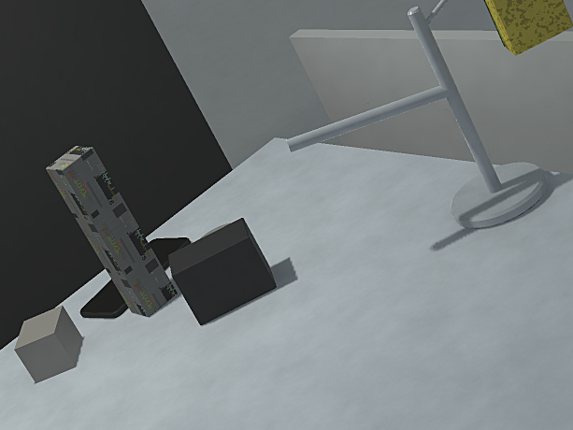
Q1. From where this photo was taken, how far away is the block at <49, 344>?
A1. Around 159 centimetres

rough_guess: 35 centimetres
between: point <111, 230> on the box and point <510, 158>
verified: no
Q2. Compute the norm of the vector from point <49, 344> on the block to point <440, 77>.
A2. Around 54 centimetres

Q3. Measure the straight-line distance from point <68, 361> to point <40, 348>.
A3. Around 3 centimetres

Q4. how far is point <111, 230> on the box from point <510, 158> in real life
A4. Around 49 centimetres

